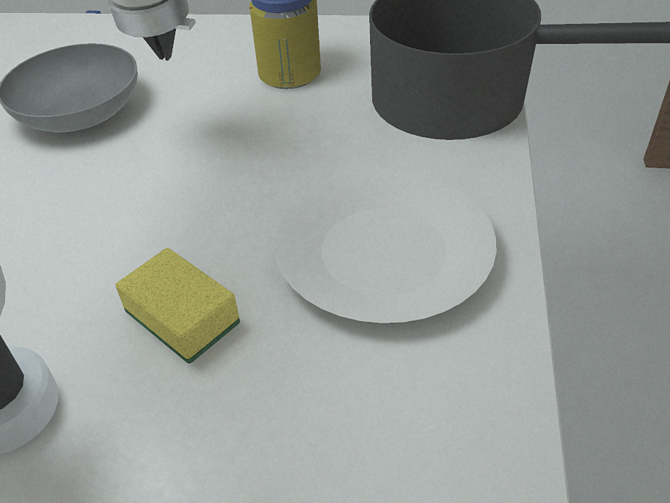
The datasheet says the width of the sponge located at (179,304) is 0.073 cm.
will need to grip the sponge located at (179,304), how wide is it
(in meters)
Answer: 0.073 cm can't be right. It looks like about 0.073m.
